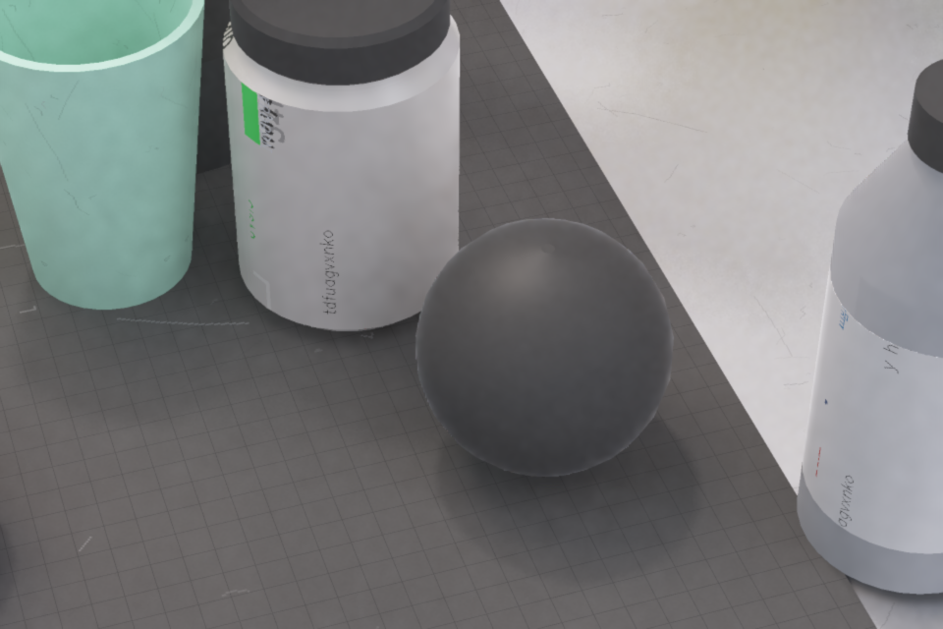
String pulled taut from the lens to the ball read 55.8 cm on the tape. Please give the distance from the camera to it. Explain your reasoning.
Distance ≈ 55.8 cm (from the question)
So the depth is 55.8 cm.
